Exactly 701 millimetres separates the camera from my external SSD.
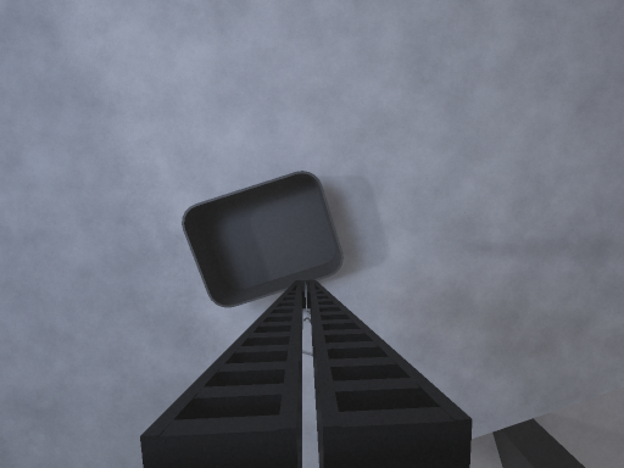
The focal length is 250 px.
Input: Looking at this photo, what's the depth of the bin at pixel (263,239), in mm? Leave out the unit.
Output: 325
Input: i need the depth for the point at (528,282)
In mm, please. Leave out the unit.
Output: 347
